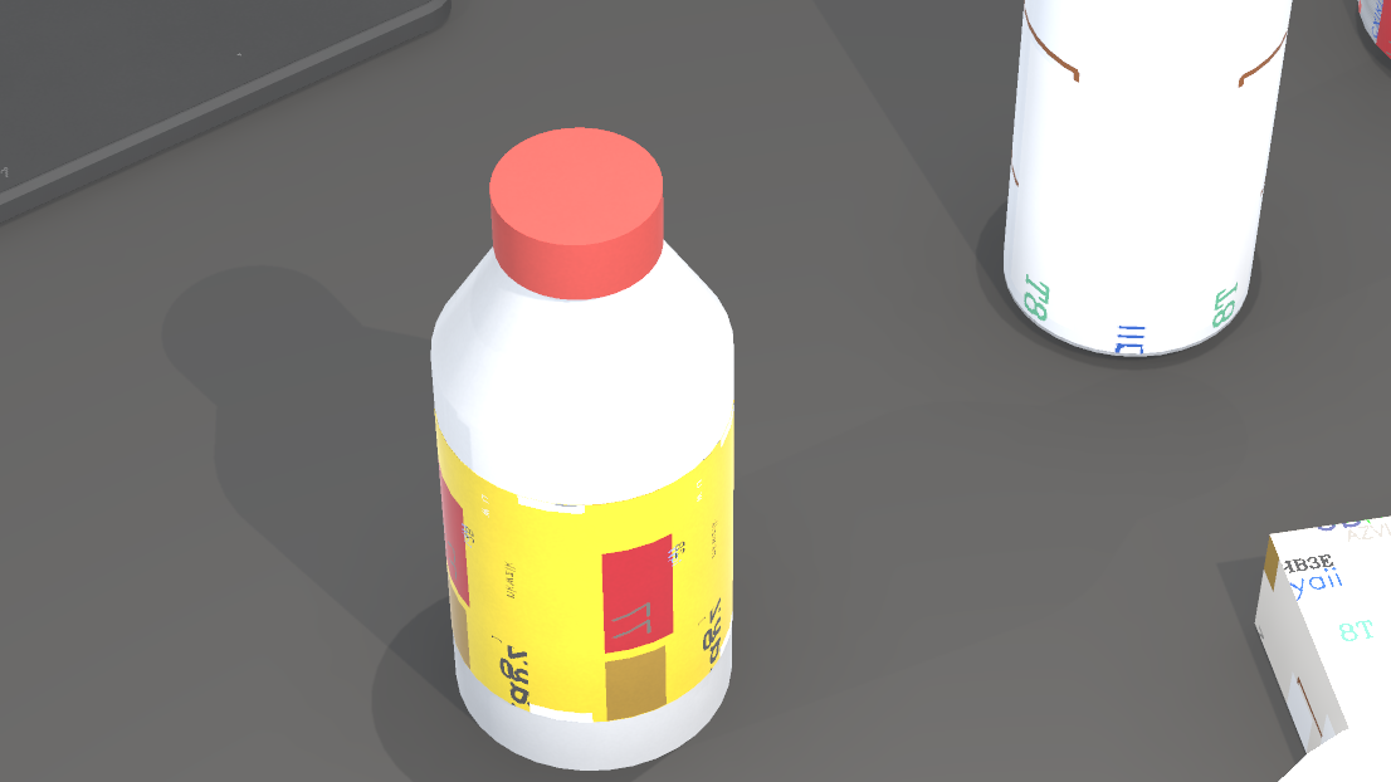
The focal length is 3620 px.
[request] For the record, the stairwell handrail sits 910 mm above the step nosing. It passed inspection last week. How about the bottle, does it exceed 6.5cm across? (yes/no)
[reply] No.
